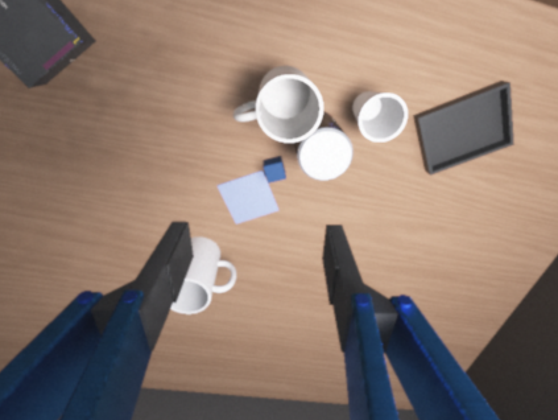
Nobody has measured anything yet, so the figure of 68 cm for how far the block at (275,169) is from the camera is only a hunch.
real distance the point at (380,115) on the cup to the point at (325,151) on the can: 14.1 cm
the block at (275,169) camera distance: 48.6 cm
